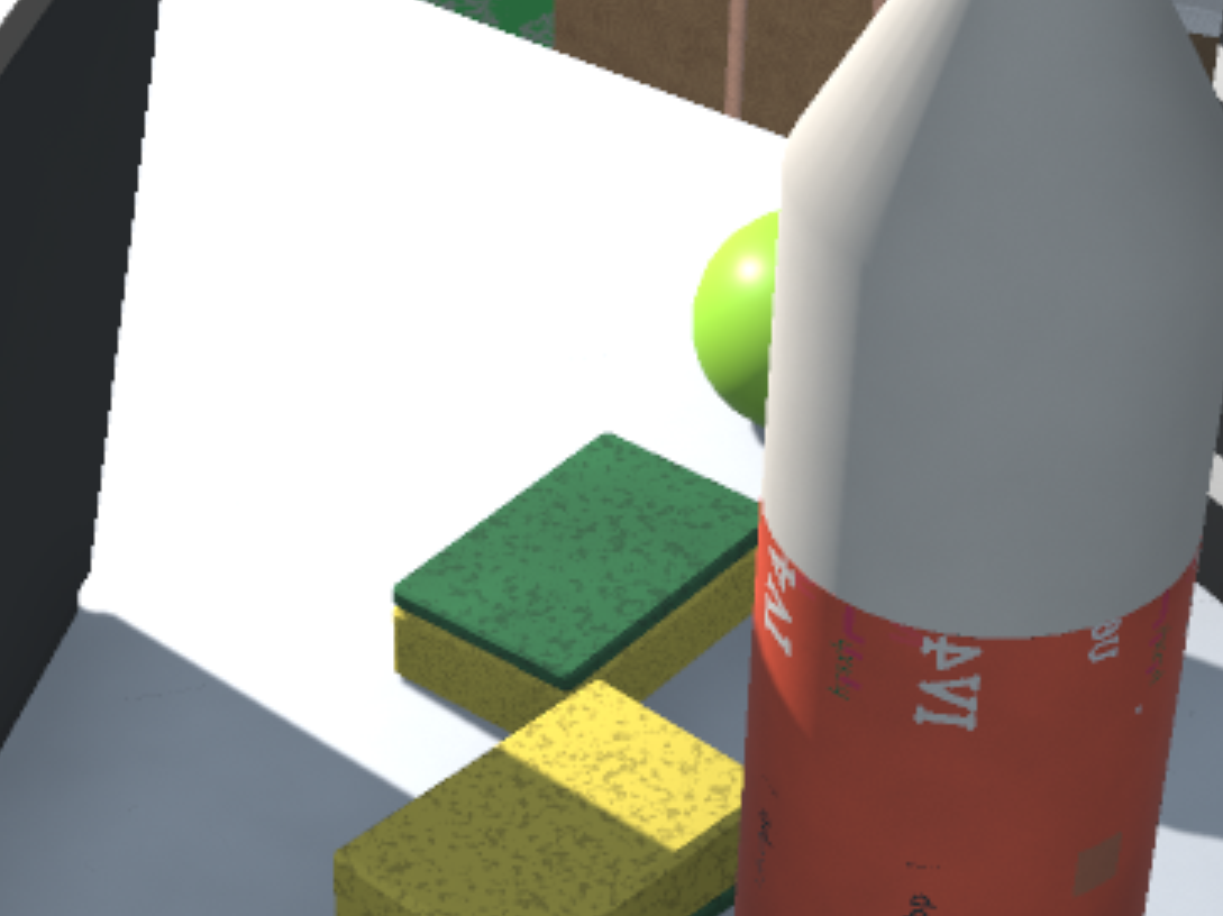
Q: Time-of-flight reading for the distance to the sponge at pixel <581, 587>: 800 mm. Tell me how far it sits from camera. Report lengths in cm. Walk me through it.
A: Depth ≈ 80.0 cm (from the question)
So the depth is 80.0 cm.
